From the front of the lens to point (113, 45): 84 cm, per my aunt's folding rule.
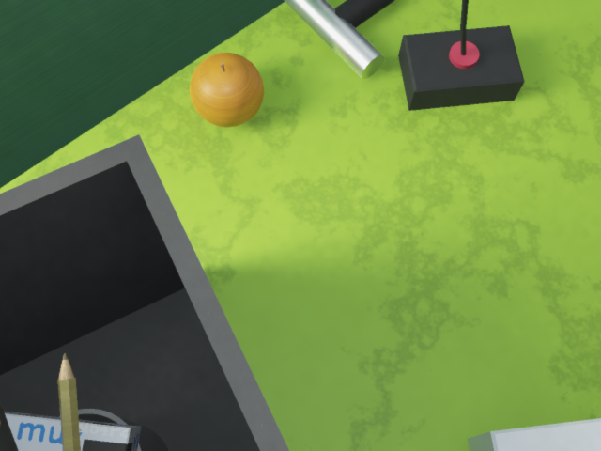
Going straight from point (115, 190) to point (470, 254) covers 30.5 cm.
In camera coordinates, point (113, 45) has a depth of 84 cm.
